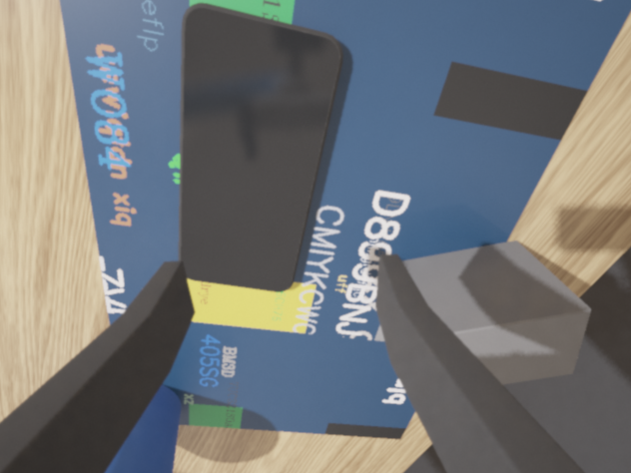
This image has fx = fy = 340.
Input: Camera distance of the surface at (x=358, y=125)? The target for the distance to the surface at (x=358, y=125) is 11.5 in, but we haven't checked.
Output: 7.1 in.
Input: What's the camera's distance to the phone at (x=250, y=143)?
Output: Estimated at 6.9 in.
